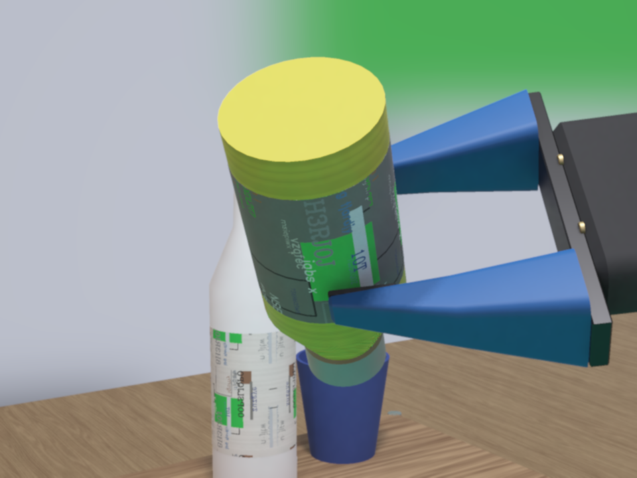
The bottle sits 31.2 cm from the camera.
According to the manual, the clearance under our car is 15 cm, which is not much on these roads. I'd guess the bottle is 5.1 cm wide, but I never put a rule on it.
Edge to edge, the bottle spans 5 cm.
